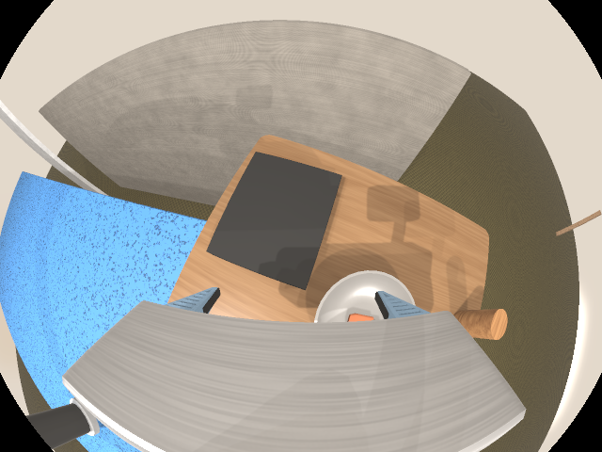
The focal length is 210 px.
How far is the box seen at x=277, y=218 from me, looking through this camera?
The camera sees the box seen at x=277, y=218 at a depth of 23.9 centimeters.

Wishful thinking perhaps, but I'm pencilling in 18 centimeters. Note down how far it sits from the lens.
The depth of the box seen at x=277, y=218 is 23.9 centimeters.

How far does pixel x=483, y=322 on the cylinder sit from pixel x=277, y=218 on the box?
Going straight from pixel x=277, y=218 on the box to pixel x=483, y=322 on the cylinder covers 28 centimeters.

